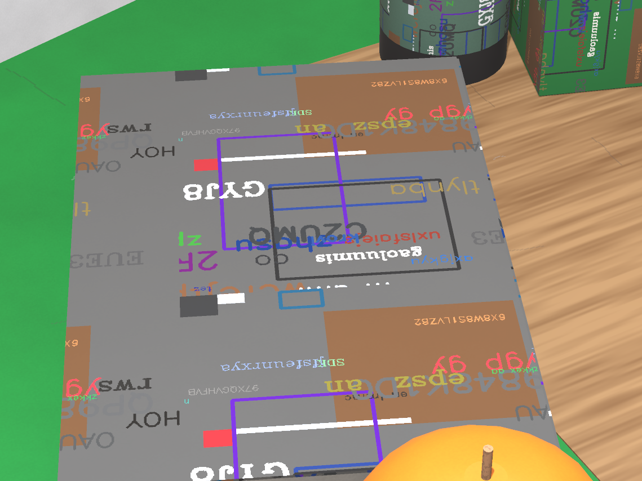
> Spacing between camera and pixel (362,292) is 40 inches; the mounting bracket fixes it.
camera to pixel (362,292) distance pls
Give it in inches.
40
